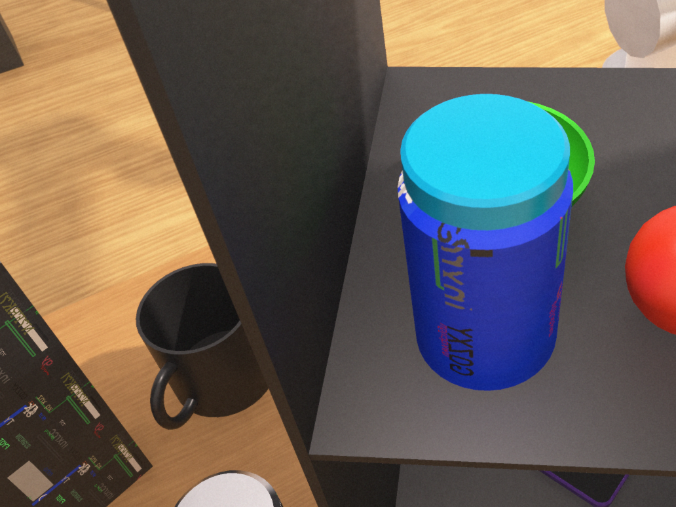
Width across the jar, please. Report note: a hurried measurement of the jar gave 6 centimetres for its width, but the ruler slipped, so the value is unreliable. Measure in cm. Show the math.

Depth ≈ 28.3 cm
Endpoints: (405, 249), (568, 234)
Size in the image = sqrt((568 - 405)^2 + (249 - 234)^2) = 164 px
Focal length ≈ 760 px
Physical size = depth * size in the image / focal length = 28.3 * 164 / 760 = 6.1 cm
